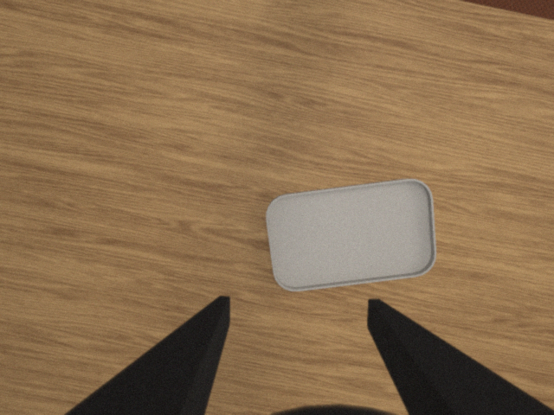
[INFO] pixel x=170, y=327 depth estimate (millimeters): 445
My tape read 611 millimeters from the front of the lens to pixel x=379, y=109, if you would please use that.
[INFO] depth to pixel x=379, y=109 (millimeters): 611
